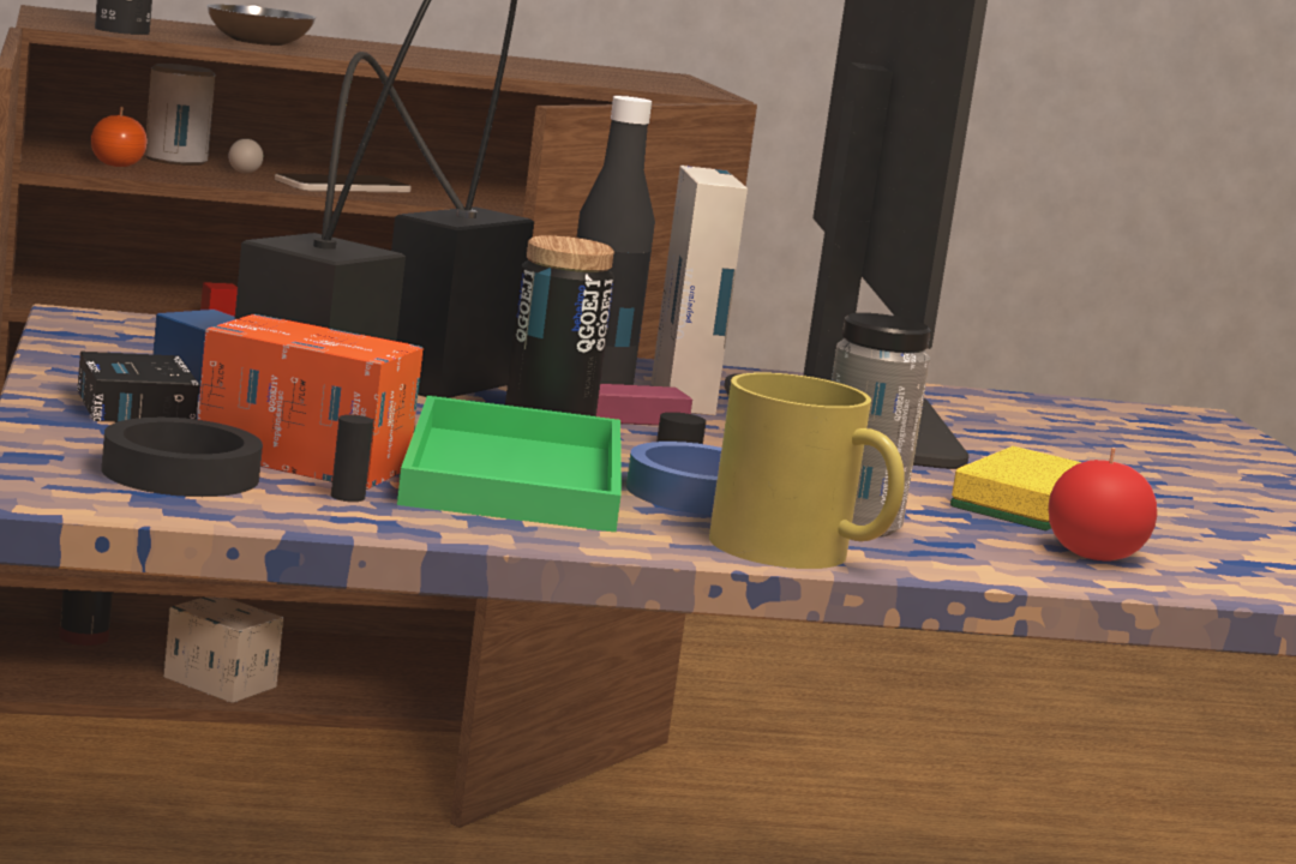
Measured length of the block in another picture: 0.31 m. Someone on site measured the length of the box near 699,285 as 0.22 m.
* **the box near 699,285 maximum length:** 0.22 m
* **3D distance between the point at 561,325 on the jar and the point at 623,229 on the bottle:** 0.21 m
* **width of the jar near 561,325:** 0.08 m
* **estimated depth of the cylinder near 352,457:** 1.84 m
